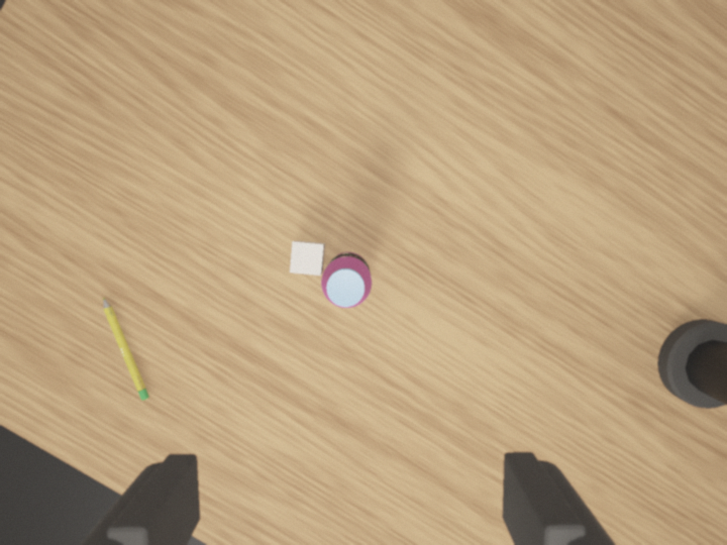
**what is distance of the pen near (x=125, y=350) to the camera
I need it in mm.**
~529 millimeters

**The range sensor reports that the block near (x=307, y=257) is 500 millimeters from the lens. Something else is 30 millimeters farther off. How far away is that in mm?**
530 millimeters

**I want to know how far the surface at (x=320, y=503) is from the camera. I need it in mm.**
~557 millimeters

